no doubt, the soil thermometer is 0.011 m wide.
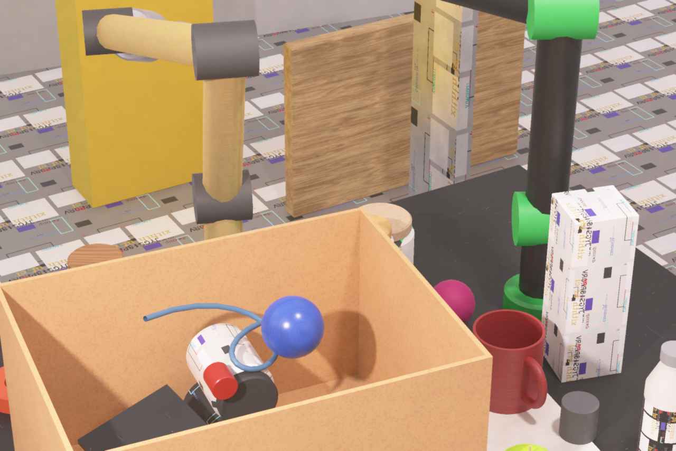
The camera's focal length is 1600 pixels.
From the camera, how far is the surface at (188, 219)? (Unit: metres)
3.72 m
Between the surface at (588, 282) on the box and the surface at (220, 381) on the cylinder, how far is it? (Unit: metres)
0.45 m
